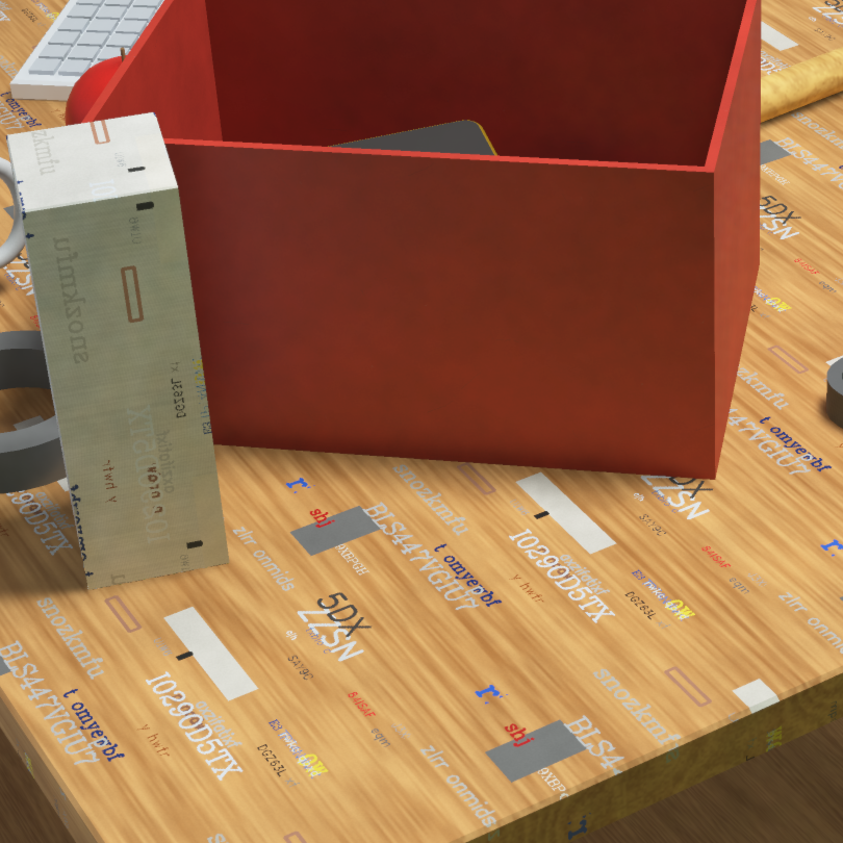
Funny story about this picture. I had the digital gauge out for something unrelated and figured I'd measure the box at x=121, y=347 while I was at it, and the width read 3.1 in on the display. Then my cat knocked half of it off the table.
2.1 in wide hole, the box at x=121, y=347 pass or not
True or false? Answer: false
